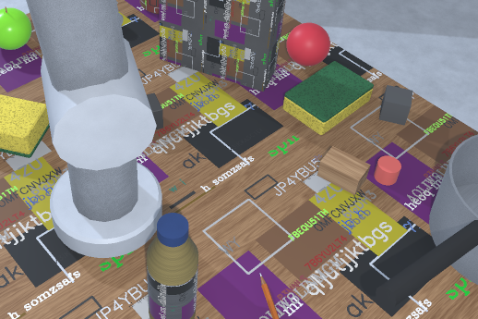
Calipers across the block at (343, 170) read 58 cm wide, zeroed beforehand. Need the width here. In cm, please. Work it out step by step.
58 cm can't be right, so I'll go by the picture.
Depth ≈ 84.0 cm
Edges: (322, 159), (364, 181)
Apparent span = √((364 − 322)² + (181 − 159)²) = 47 px
Focal length ≈ 660 px
Actual span = depth × apparent span / focal length = 84.0 × 47 / 660 = 6.0 cm
